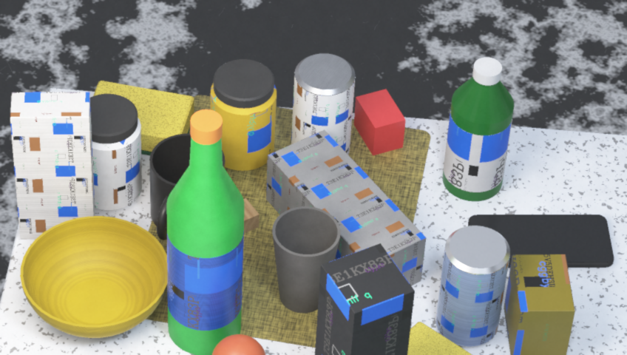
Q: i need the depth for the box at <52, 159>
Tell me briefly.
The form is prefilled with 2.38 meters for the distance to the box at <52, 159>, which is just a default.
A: Approximately 2.21 meters.
